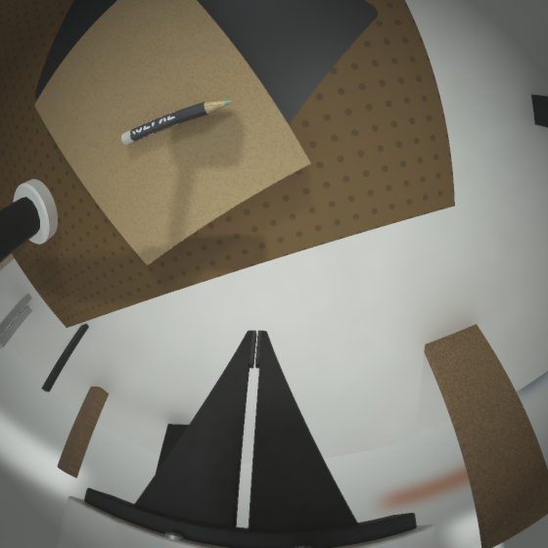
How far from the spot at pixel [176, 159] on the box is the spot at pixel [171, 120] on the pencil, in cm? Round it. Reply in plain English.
I'd say 3 centimetres.
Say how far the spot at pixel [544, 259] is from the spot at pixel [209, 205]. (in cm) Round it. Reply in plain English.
It comes to 227 centimetres.
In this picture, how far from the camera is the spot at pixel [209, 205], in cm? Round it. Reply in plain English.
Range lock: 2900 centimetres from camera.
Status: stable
That 2900 centimetres doesn't fit this picture. I'd estimate 20 centimetres.
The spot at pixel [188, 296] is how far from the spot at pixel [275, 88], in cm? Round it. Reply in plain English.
Somewhere around 125 centimetres.
